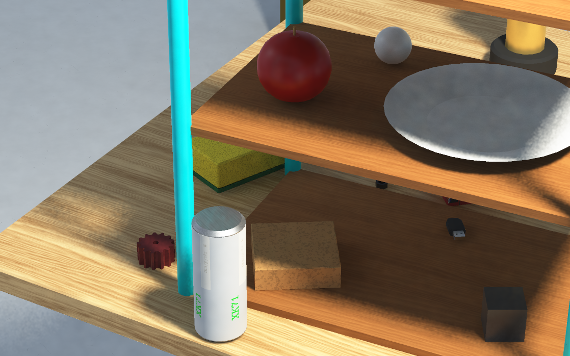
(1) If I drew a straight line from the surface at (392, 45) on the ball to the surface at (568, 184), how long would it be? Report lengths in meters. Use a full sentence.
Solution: The distance from the surface at (392, 45) on the ball to the surface at (568, 184) is 0.28 m.
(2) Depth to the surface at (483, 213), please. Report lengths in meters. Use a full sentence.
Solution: The distance between the lens and the surface at (483, 213) is 1.78 m.
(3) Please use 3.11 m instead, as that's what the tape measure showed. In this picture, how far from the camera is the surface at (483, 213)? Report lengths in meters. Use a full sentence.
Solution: The distance from the camera to the surface at (483, 213) is 3.11 m.
